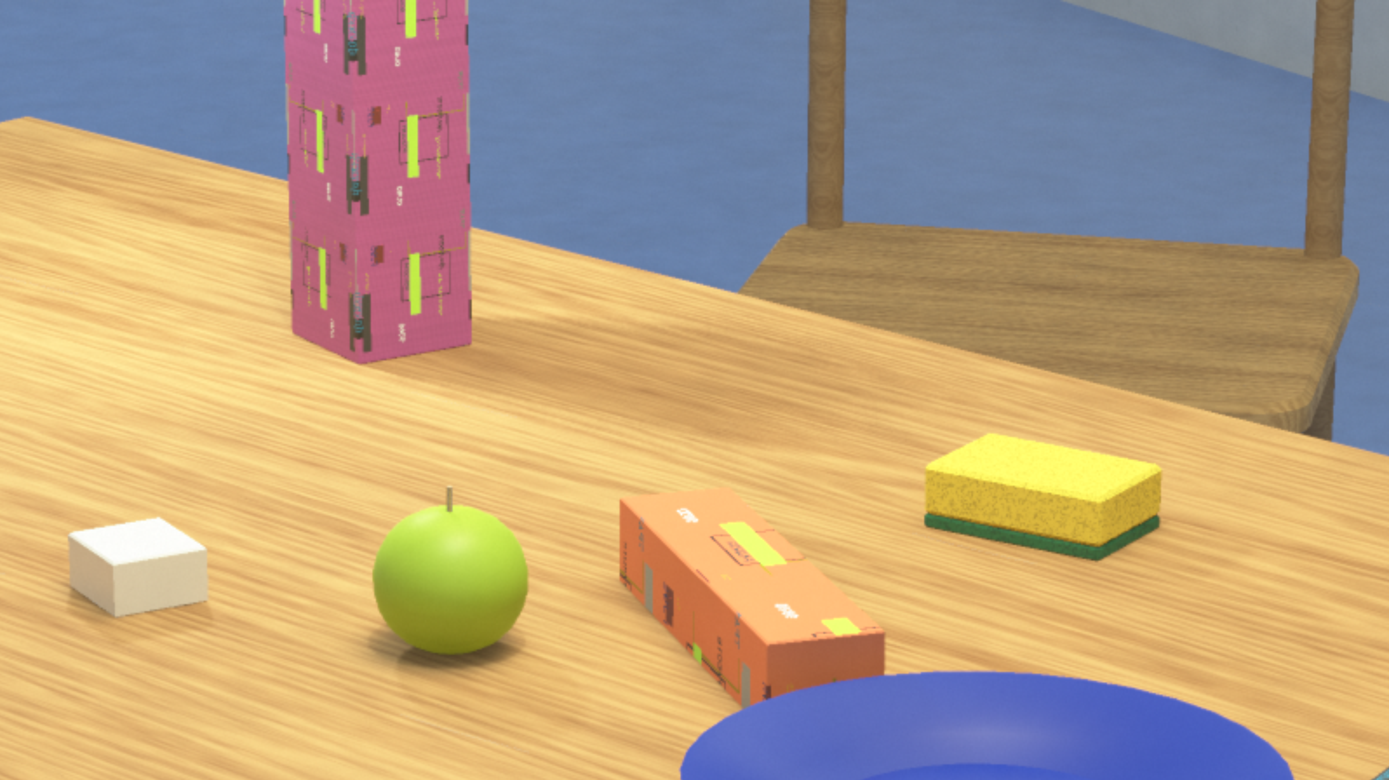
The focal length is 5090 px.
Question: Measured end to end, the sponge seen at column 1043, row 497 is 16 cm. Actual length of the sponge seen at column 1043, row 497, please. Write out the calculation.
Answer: Physical size = 16.0 cm (your figure)
No estimate is needed, so the answer is 16.0 cm.
